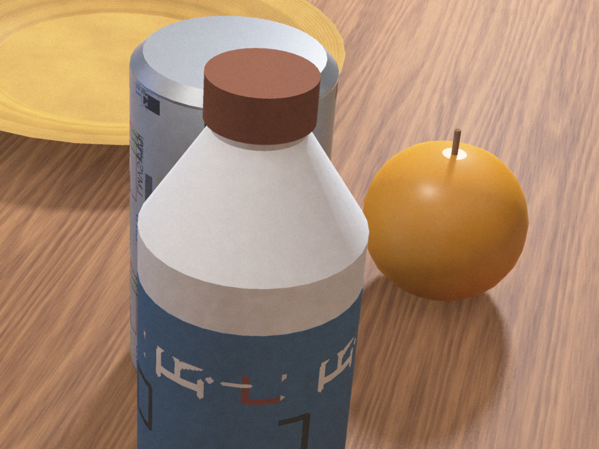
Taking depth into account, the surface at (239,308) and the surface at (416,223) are 15.9cm apart.
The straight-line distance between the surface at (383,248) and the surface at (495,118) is 18.6cm.
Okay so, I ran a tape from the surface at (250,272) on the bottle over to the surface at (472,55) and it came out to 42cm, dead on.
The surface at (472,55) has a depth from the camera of 72.3cm.
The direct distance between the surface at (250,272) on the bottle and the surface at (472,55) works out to 42cm.
